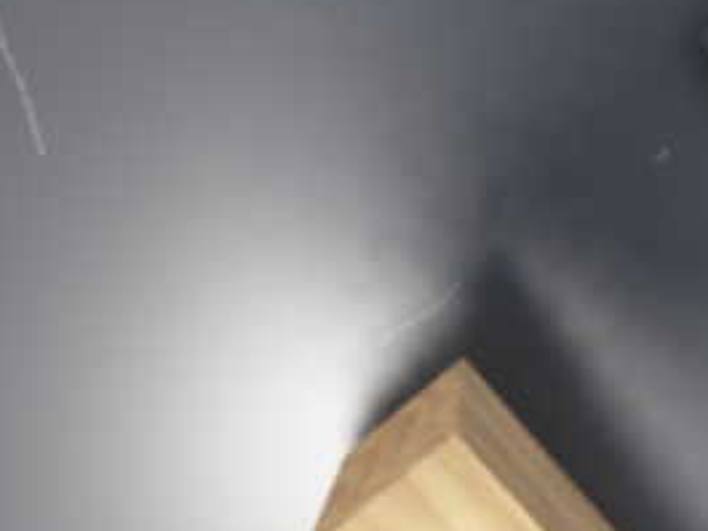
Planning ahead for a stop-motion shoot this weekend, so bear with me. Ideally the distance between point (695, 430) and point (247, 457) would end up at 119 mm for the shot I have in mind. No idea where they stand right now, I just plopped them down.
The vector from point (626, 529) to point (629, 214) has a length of 61 mm.
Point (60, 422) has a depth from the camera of 220 mm.
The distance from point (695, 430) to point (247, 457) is 85 mm.
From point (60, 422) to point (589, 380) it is 99 mm.
